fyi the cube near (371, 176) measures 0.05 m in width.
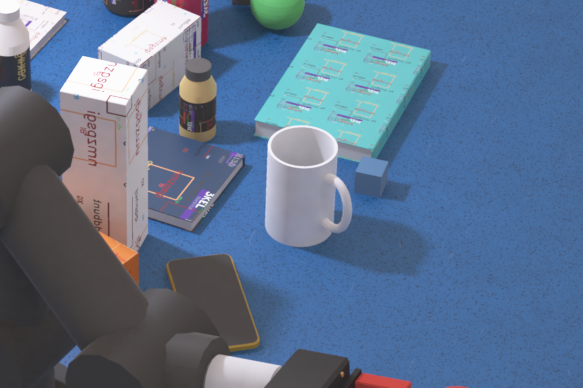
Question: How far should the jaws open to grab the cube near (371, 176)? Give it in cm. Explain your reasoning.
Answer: Real span = 5.0 cm (given)
Answer: 5.0 cm
